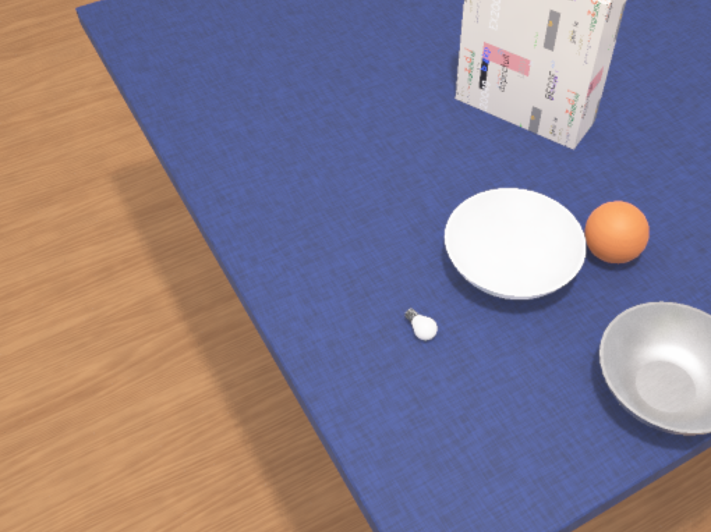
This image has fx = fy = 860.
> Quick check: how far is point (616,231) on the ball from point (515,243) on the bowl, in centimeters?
Looks like 11 centimeters.
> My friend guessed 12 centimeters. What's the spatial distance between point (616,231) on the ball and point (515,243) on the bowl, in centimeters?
approx 11 centimeters
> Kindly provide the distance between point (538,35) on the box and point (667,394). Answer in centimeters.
~42 centimeters
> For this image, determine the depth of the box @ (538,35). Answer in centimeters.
About 96 centimeters from the camera.
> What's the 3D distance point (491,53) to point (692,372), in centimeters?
Roughly 43 centimeters.
